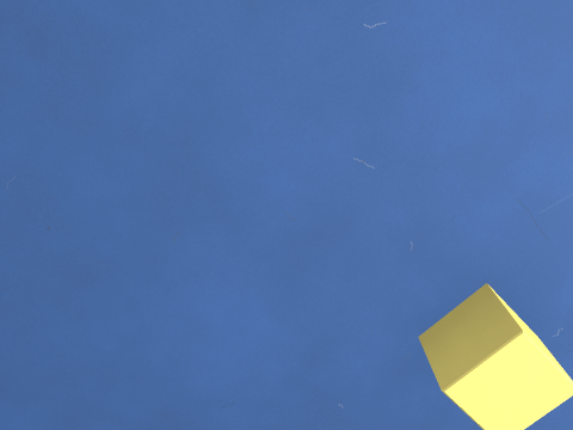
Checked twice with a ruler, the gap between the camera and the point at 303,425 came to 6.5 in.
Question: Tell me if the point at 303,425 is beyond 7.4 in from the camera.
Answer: no

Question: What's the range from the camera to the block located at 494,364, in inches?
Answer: roughly 5.1 in

